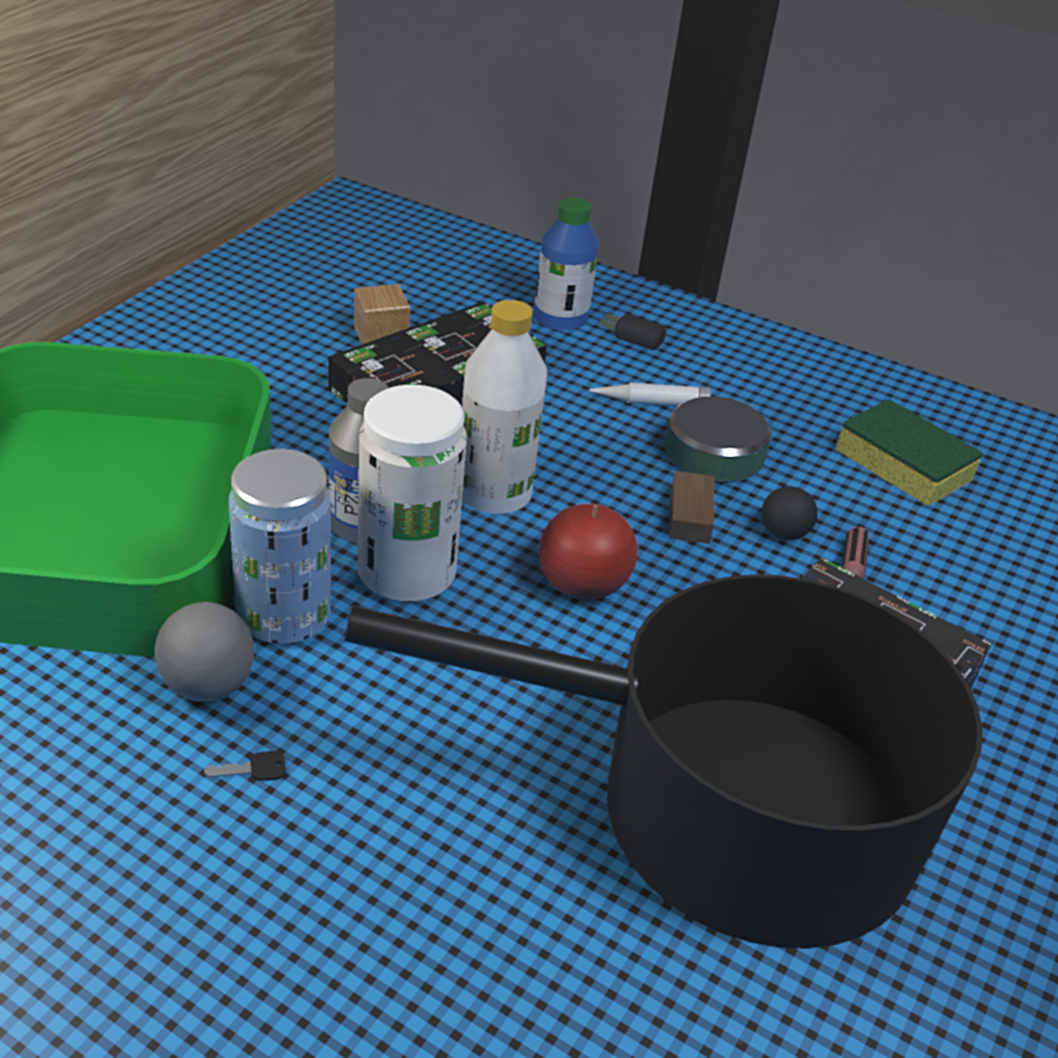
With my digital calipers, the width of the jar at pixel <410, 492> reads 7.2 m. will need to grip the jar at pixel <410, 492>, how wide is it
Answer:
Roughly 7.2 cm. The 7.2 m figure must have the wrong number or unit.
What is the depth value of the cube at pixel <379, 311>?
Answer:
122.3 cm.
